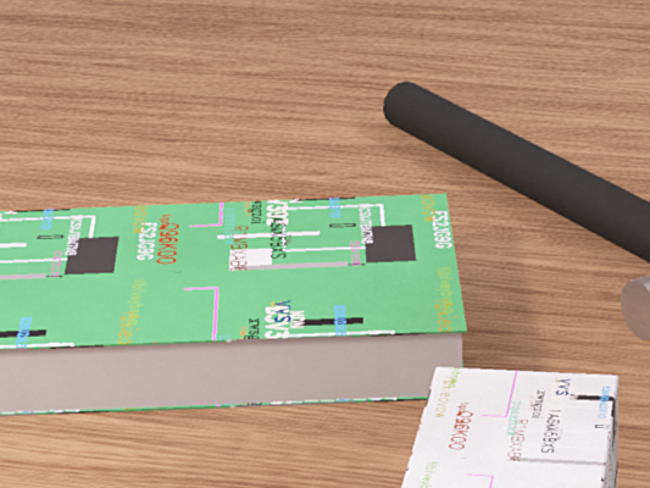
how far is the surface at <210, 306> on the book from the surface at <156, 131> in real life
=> approximately 291 millimetres
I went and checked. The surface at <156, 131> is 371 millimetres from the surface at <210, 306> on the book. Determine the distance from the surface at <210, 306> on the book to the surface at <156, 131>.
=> 371 millimetres
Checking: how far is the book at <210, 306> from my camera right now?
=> approximately 1365 millimetres
